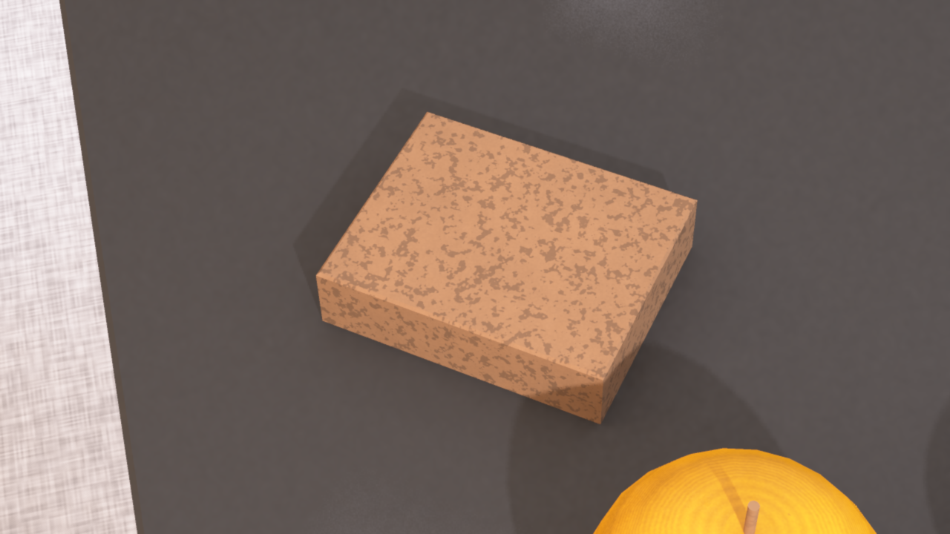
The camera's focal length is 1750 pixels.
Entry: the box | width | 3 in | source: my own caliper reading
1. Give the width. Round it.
3 in.
